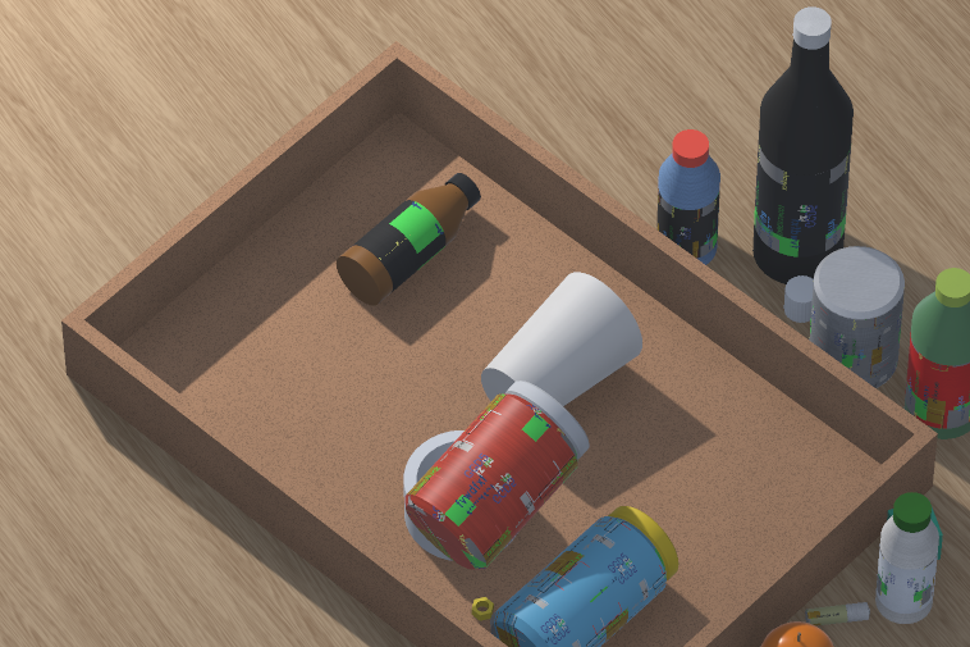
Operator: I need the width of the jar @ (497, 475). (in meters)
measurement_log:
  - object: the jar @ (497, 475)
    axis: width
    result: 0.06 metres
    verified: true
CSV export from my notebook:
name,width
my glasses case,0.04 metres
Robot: 0.06
